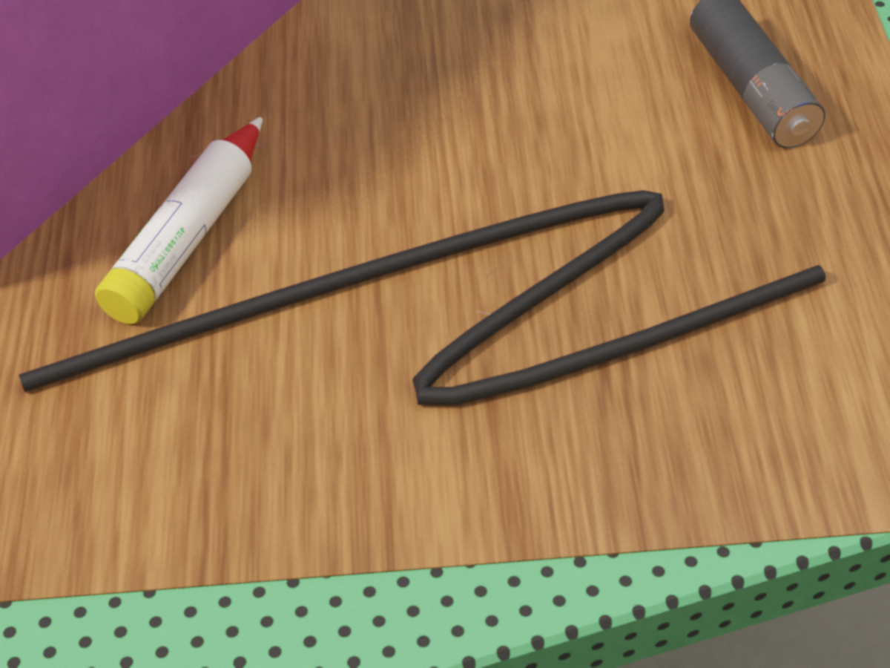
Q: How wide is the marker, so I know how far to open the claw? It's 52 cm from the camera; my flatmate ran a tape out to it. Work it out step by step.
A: Distance from the camera: about 52.0 cm, as given
Edges: (165, 201), (205, 232)
Apparent size = sqrt((205 - 165)^2 + (232 - 201)^2) = 51 px
Focal length: about 1510 px
Real size = distance from the camera * apparent size / focal length = 52.0 * 51 / 1510 = 1.8 cm
